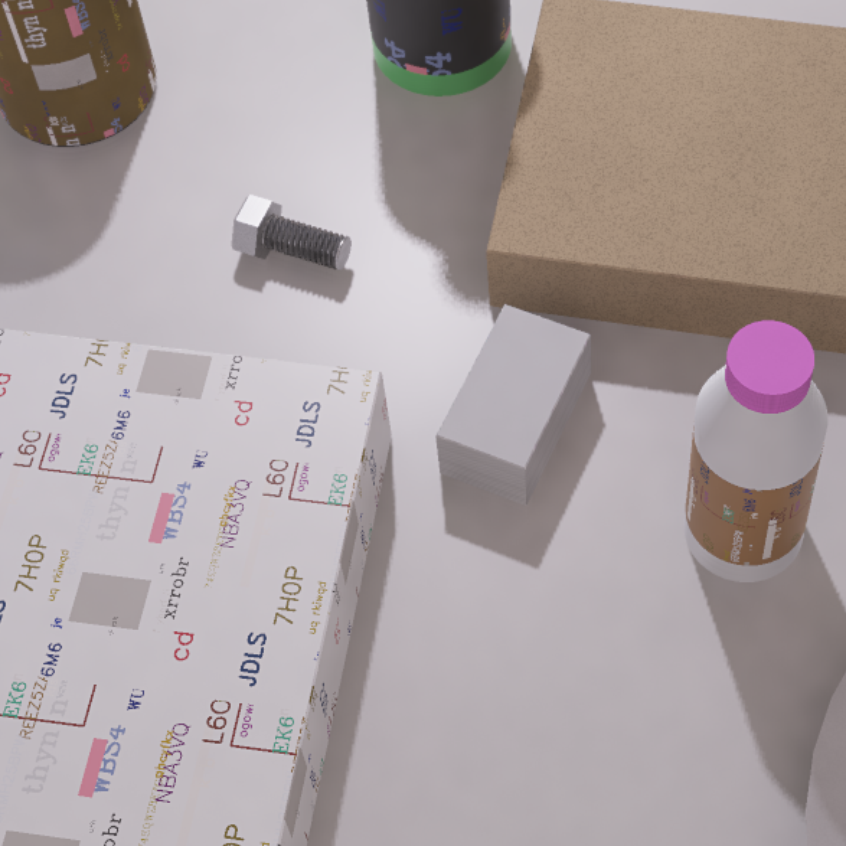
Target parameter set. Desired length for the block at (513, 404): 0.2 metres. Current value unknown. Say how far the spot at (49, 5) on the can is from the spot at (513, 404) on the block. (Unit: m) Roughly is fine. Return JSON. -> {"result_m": 0.26}
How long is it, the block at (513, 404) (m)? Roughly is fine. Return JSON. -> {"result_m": 0.07}
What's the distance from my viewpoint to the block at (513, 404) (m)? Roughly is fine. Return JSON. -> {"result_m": 0.78}
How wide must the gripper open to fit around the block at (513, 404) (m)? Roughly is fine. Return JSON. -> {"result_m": 0.04}
